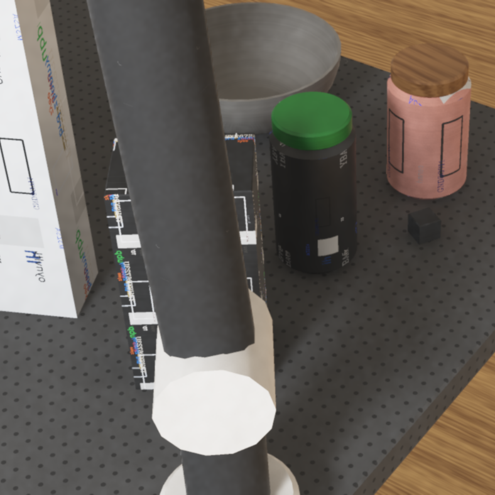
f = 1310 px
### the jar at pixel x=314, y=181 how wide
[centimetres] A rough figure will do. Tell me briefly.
About 6 centimeters.

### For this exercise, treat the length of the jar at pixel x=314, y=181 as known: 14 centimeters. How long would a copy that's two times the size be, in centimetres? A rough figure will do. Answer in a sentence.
That comes to 28 centimeters.

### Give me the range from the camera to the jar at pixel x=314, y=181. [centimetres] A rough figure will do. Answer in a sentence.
It's 95 centimeters away.

